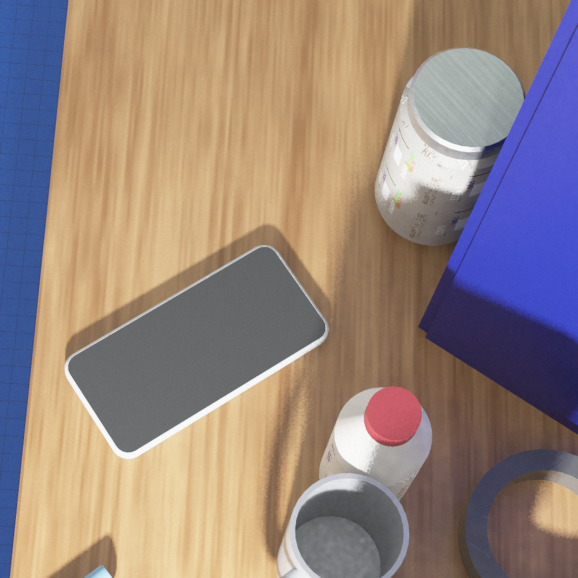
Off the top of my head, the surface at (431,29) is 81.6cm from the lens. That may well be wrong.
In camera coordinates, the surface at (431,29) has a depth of 108.8cm.
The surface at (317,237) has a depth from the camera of 102.6cm.
